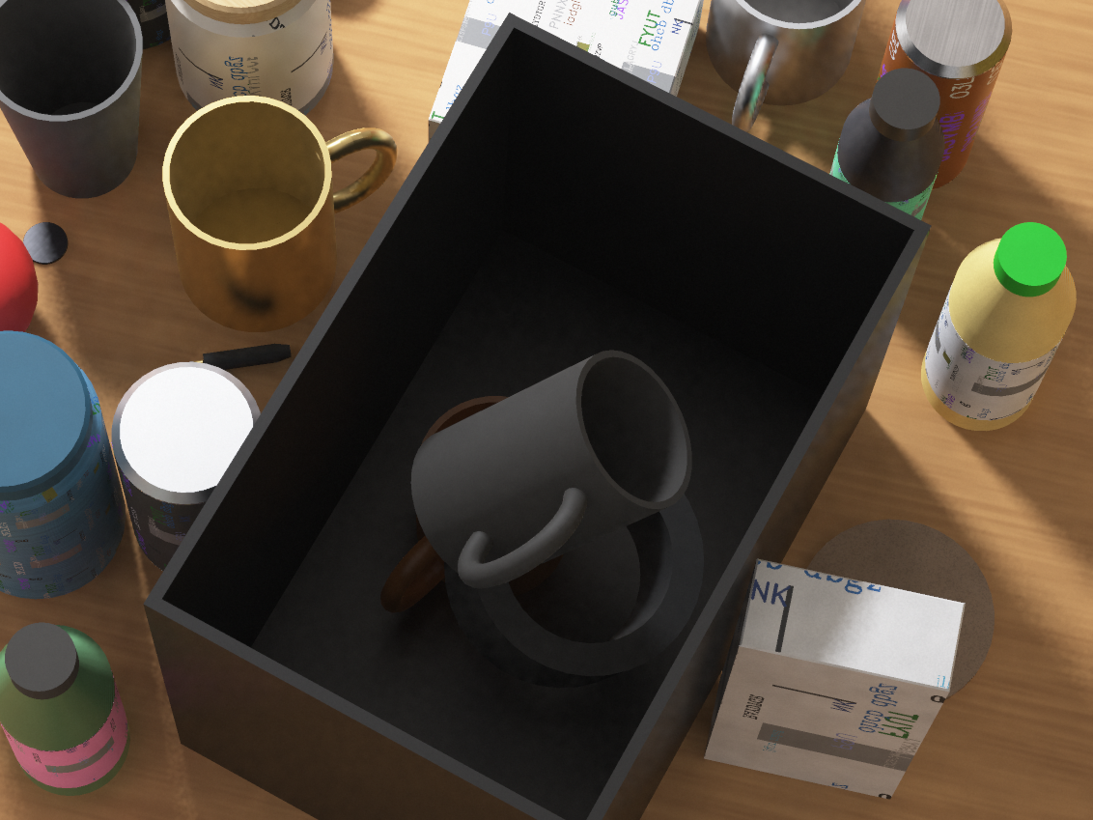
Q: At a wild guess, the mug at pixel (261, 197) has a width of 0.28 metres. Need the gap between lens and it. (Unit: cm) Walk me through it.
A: Physical size ≈ 9.3 cm
Opposite edges: (165, 154), (335, 245)
Size in pixels = √((335 − 165)² + (245 − 154)²) = 193 px
Focal length ≈ 3370 px
Depth = focal length × physical size ÷ size in pixels = 3370 × 9.3 ÷ 193 = 162.4 cm
